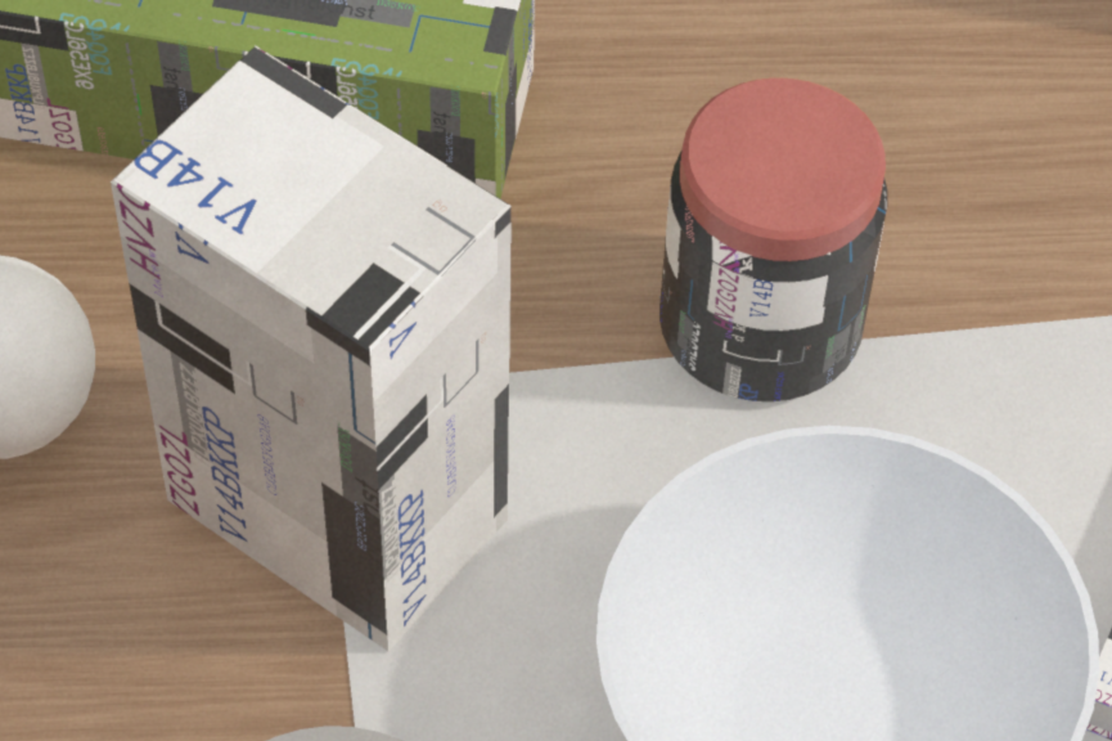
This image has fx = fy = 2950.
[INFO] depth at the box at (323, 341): 0.822 metres
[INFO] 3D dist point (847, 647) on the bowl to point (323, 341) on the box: 0.227 metres
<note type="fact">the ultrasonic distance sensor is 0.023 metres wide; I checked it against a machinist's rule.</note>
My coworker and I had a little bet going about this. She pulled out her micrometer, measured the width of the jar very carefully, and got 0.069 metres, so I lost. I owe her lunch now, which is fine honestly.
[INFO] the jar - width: 0.069 metres
